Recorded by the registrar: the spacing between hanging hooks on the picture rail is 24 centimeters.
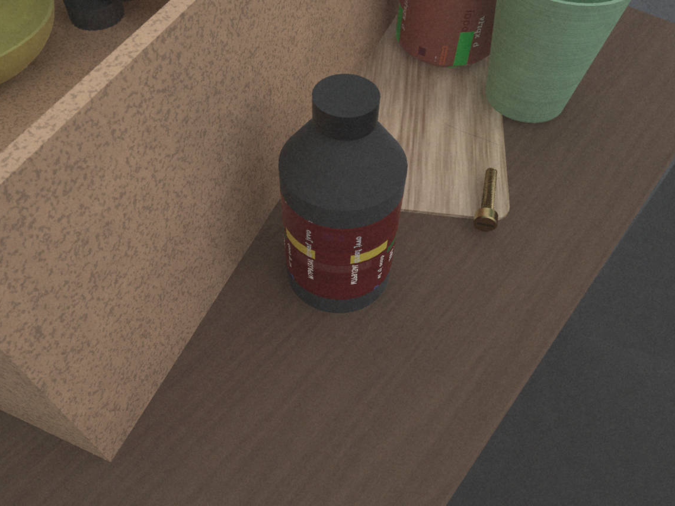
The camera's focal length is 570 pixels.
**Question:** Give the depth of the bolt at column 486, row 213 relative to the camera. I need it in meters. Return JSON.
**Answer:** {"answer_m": 0.363}

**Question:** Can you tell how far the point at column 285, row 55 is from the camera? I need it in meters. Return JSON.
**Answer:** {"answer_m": 0.321}

